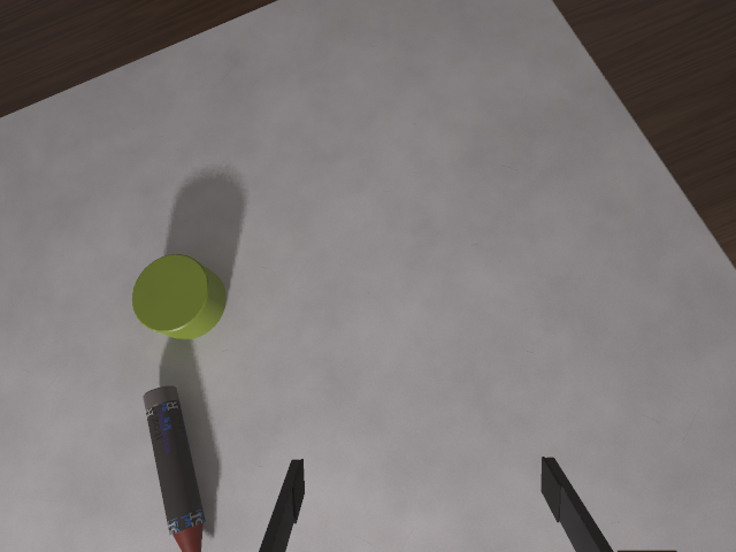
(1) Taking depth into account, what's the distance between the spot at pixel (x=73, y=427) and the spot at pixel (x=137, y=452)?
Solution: 4.6 centimetres
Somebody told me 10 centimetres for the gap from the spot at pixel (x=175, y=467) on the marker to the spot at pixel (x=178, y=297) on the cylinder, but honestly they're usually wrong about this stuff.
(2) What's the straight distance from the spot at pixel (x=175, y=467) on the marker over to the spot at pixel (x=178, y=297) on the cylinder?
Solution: 9.4 centimetres
